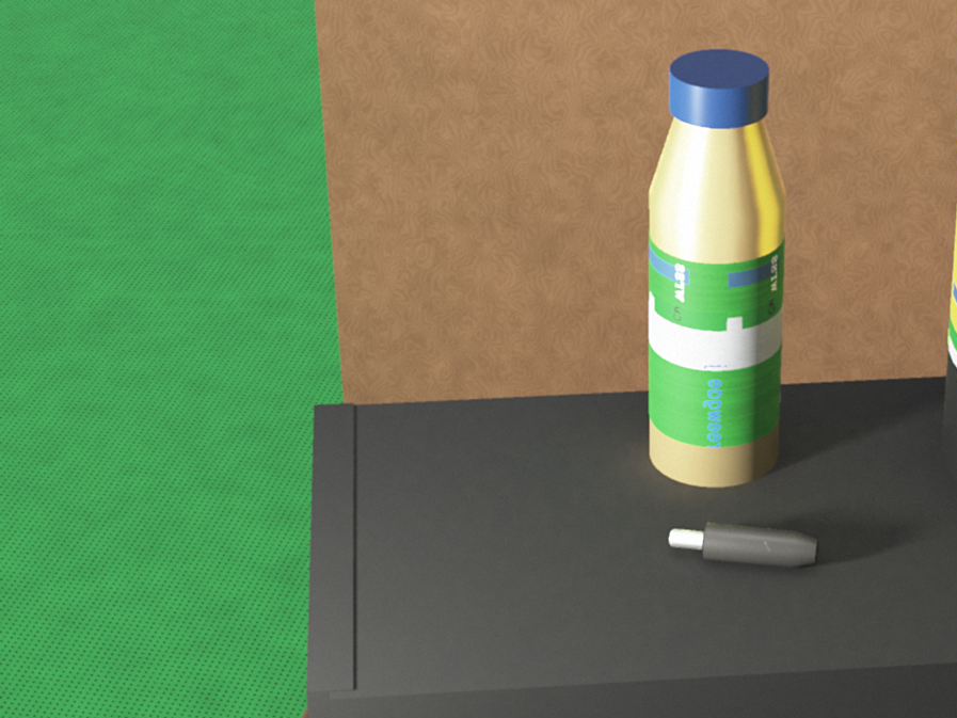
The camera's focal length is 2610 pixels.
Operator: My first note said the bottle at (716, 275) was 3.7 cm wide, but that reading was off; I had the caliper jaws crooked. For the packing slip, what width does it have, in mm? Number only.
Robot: 42
